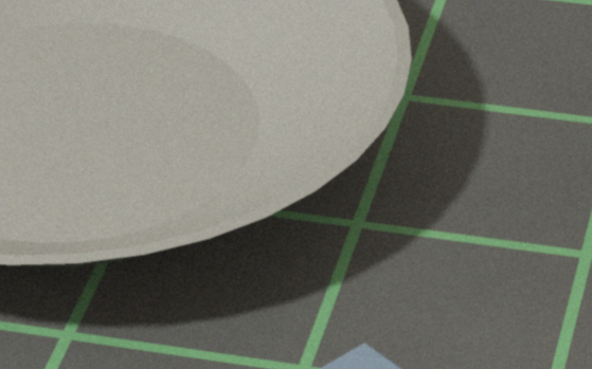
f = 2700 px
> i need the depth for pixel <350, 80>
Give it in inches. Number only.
22.9
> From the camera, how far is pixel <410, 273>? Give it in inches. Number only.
21.8
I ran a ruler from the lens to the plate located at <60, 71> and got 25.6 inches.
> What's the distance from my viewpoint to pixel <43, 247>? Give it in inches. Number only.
23.2
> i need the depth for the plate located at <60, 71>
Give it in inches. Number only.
25.6
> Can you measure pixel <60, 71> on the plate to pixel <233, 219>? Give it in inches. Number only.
4
